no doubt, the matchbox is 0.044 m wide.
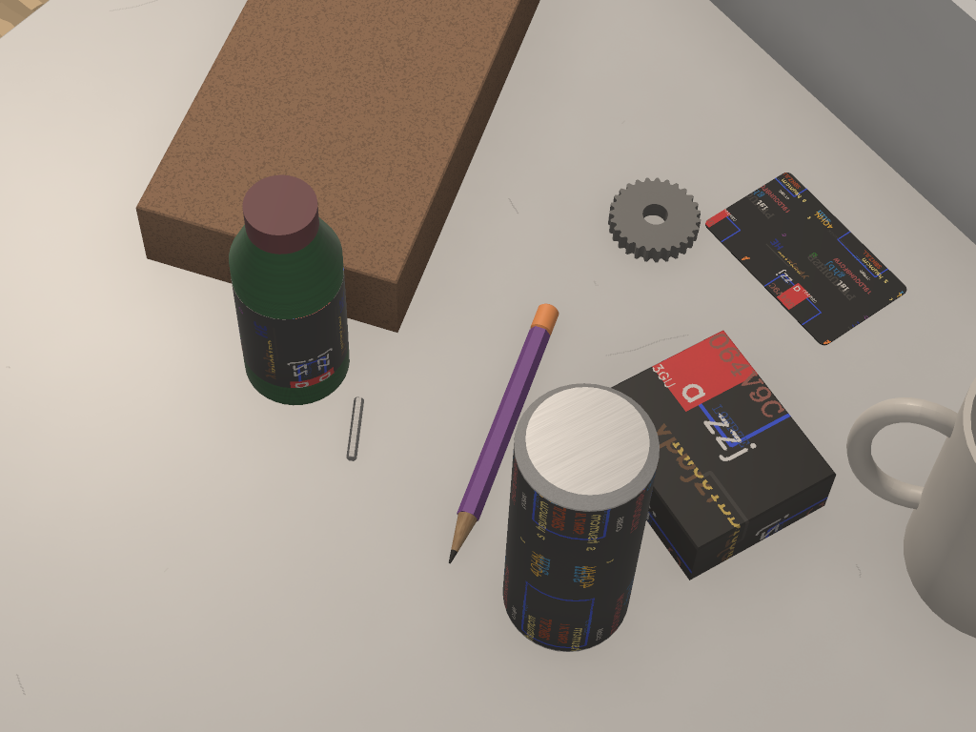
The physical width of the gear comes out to 0.04 m.
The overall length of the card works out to 0.09 m.
